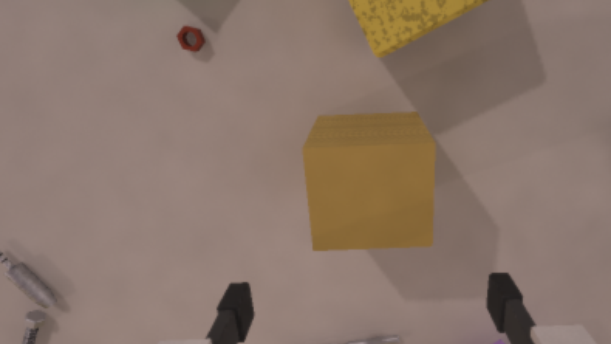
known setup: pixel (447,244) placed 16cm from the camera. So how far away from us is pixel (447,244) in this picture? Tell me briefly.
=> Using the given value, 16cm.
